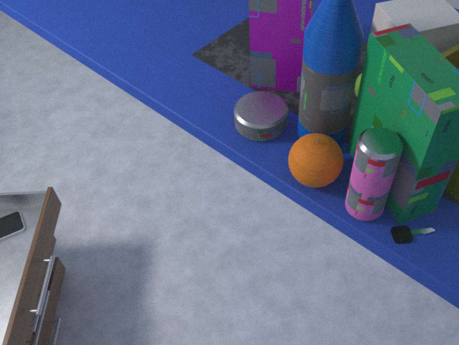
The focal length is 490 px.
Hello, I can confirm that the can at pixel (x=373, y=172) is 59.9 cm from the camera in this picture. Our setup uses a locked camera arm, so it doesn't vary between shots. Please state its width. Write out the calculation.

Distance from the camera = 59.9 cm, as given
Endpoints: (352, 167), (392, 180)
Span in pixels = √((392 − 352)² + (180 − 167)²) = 42 px
Real span = distance from the camera × span in pixels ÷ focal length = 59.9 × 42 ÷ 490 = 5.1 cm
